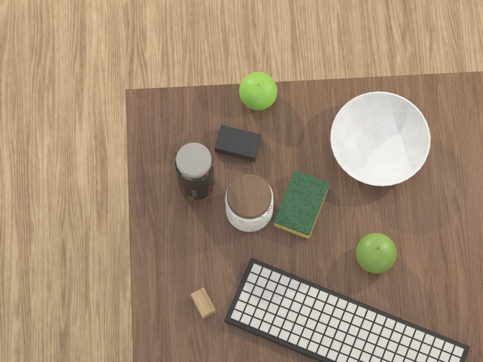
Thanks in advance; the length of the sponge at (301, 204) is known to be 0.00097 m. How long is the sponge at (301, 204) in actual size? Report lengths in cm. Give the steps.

0.00097 m can't be right, so I'll go by the picture.
Distance: about 251.6 cm
Endpoints: (290, 232), (312, 176)
Size in pixels = sqrt((312 - 290)^2 + (232 - 176)^2) = 60 px
Focal length: about 1340 px
True size = distance * size in pixels / focal length = 251.6 * 60 / 1340 = 11.3 cm
